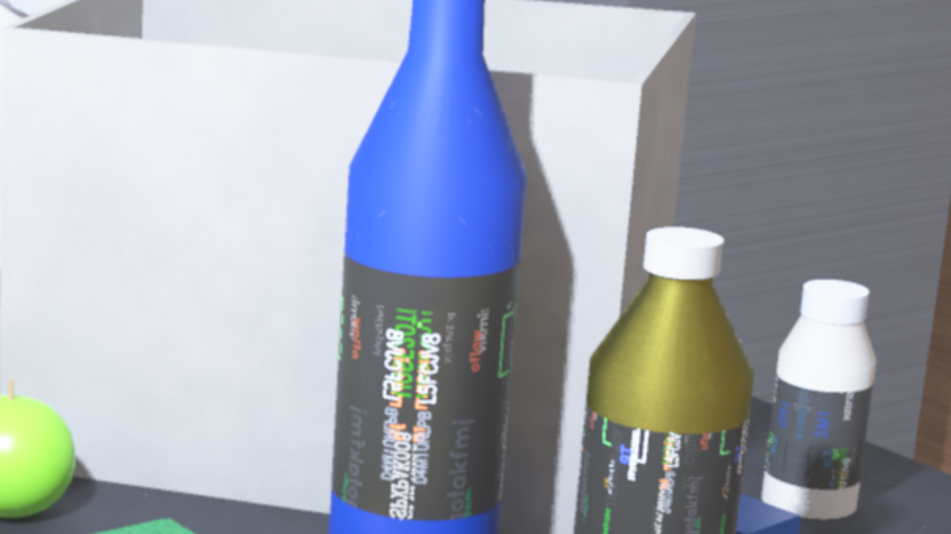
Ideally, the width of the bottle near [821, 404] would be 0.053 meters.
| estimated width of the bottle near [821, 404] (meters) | 0.045 |
